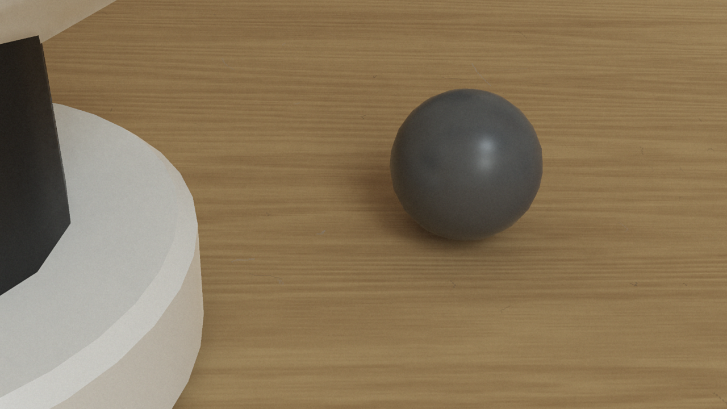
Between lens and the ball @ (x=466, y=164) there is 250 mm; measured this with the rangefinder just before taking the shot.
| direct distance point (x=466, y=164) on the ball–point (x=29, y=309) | 127 mm |
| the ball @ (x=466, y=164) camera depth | 250 mm |
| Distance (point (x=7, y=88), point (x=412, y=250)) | 142 mm |
